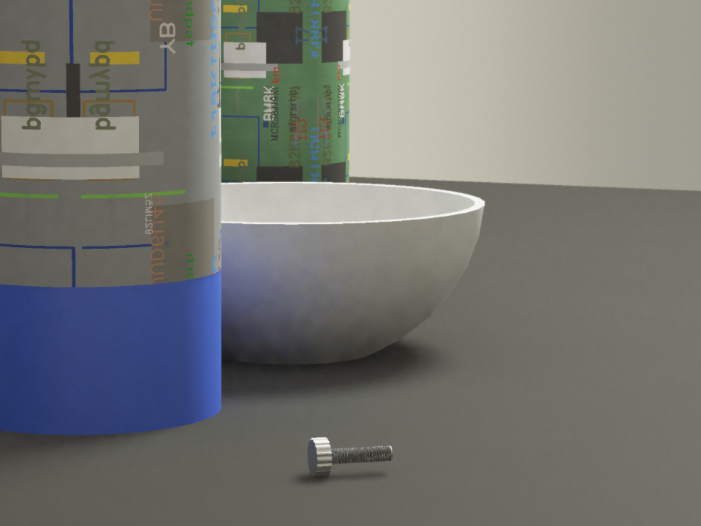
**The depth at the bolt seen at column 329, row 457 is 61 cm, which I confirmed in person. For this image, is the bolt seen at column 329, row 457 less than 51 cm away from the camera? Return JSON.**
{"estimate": false}

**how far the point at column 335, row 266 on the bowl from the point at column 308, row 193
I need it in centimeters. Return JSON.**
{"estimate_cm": 12}

